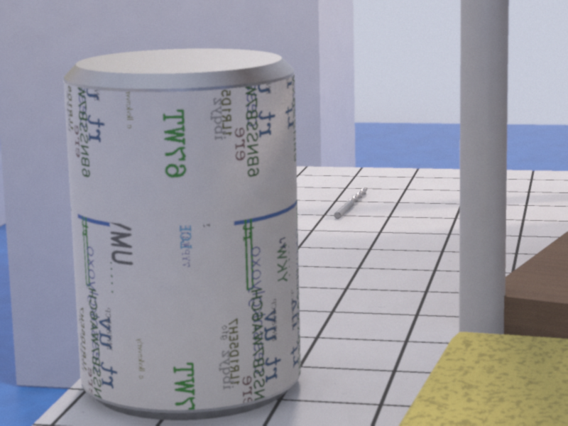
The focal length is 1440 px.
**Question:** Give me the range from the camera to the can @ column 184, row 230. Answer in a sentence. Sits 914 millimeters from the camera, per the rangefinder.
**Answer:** The depth of the can @ column 184, row 230 is 914 millimeters.

